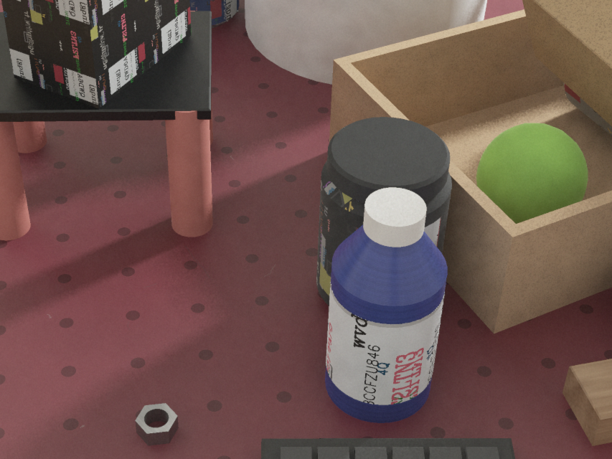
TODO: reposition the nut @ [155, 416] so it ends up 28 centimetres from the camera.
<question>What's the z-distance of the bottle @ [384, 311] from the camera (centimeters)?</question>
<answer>55.2 centimetres</answer>
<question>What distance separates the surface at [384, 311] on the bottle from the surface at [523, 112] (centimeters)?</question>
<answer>32.9 centimetres</answer>
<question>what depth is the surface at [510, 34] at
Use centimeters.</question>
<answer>79.9 centimetres</answer>
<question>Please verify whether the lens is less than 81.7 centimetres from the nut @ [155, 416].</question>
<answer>yes</answer>
